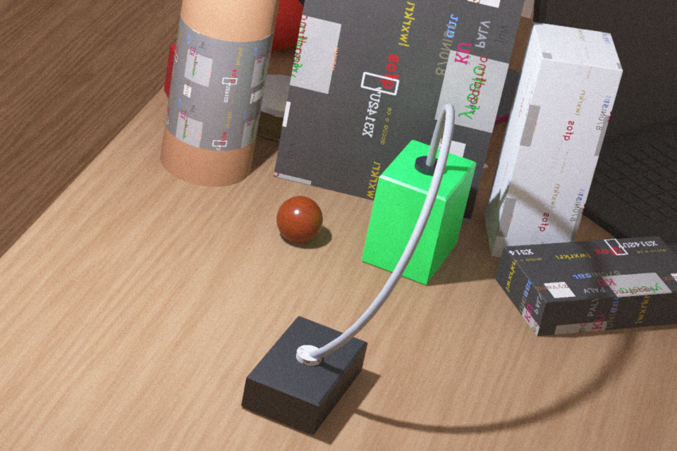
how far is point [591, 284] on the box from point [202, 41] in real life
roughly 41 centimeters

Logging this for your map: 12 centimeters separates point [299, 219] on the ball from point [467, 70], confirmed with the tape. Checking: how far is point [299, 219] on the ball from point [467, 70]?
12 centimeters

